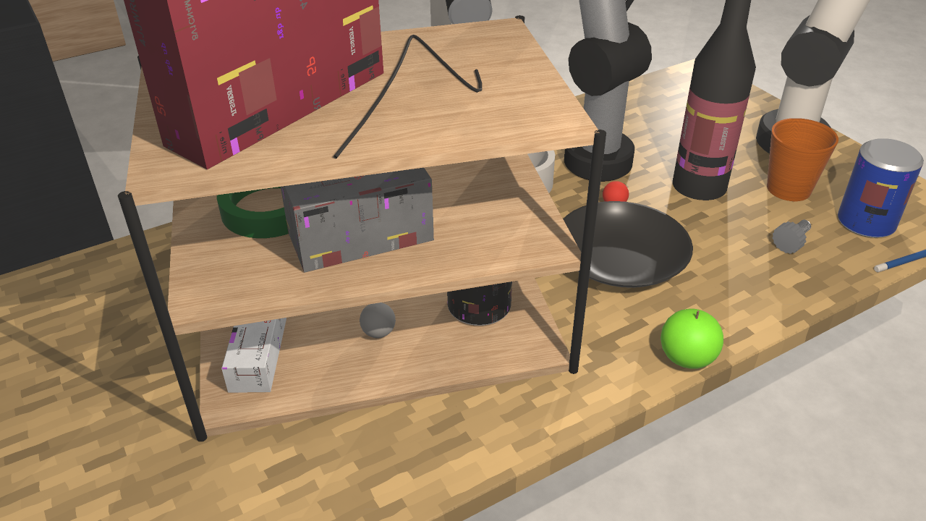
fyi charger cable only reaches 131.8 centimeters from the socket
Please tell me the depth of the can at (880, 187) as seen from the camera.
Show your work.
Physical size ≈ 12.6 cm
Opposite edges: (860, 234), (897, 140)
Size in the image = √((897 − 860)² + (234 − 140)²) = 101 px
Focal length ≈ 840 px
Distance from the camera = focal length × physical size / size in the image = 840 × 12.6 / 101 = 104.8 cm
